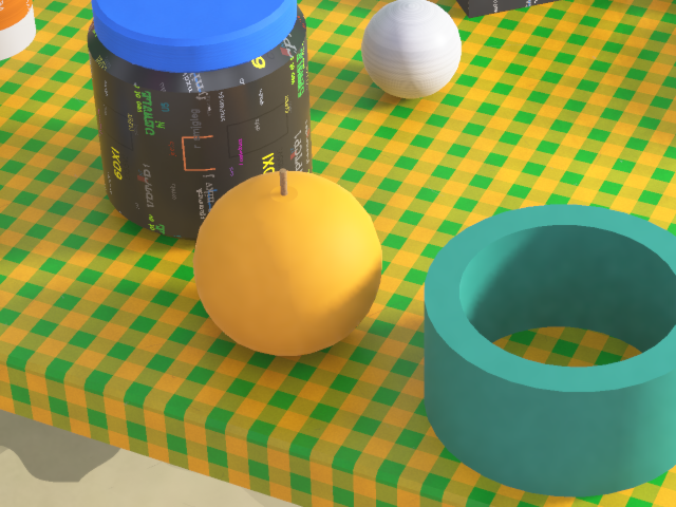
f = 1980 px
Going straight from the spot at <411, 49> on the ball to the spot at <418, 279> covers 4.6 inches.
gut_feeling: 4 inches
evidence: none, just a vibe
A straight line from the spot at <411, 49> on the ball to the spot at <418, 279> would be 4.6 inches long.
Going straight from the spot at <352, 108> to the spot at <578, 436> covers 9.7 inches.
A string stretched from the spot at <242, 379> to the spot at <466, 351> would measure 4 inches.
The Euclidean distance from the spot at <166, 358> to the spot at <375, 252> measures 3.5 inches.
